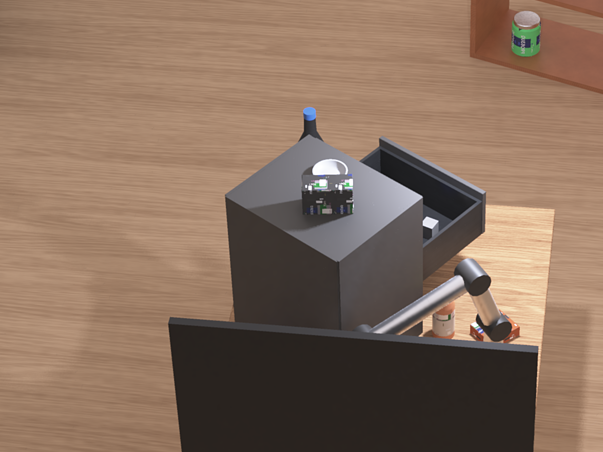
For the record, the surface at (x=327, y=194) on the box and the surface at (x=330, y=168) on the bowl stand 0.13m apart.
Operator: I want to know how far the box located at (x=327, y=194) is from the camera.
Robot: ~3.85m
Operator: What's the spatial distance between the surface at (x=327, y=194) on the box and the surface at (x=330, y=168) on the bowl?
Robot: 0.13m
